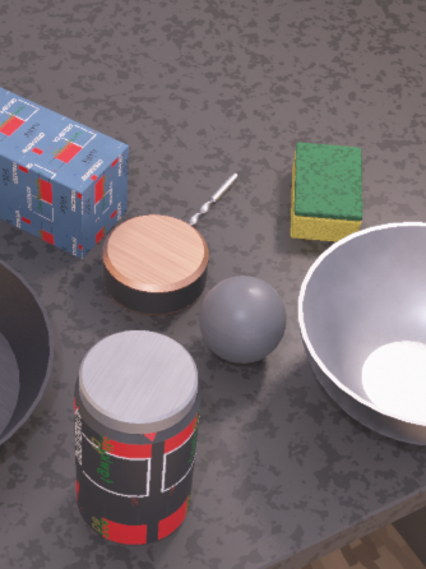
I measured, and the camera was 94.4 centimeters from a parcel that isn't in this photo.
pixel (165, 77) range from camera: 122.3 centimeters
